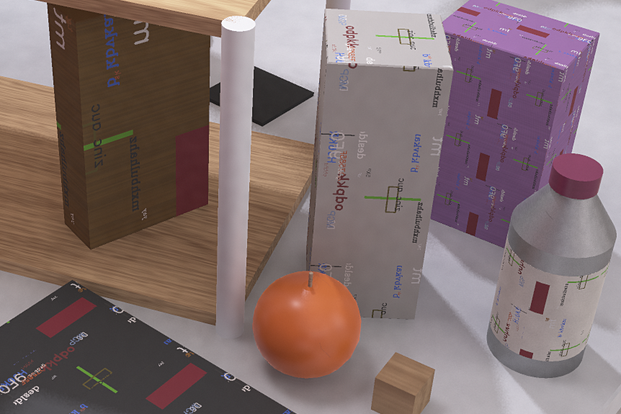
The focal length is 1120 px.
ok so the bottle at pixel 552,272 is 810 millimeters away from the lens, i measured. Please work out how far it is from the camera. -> It's 810 millimeters.
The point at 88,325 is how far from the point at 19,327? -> Straight line: 51 millimeters.
